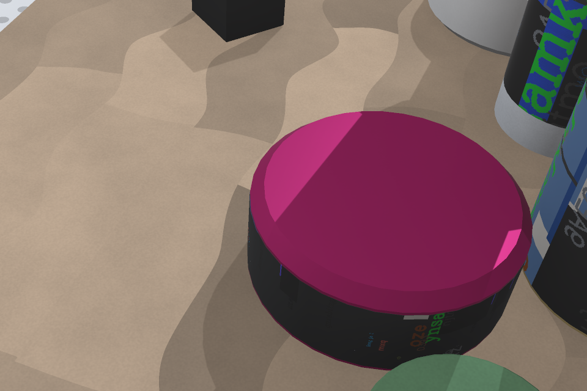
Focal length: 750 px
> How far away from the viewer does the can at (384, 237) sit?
roughly 8.2 inches
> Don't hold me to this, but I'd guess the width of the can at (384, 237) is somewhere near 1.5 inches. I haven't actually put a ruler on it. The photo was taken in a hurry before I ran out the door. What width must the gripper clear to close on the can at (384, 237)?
roughly 3.1 inches
